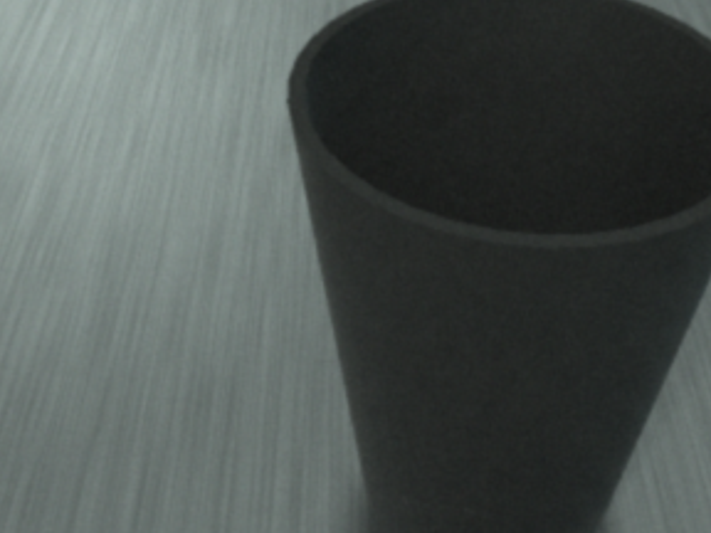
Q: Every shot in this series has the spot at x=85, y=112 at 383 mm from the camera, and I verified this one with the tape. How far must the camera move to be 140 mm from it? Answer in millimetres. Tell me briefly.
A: That would be 243 mm.
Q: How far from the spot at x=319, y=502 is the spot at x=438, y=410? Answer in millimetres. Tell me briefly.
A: Straight line: 71 mm.
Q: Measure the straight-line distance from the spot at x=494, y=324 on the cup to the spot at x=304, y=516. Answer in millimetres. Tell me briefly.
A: It comes to 100 mm.
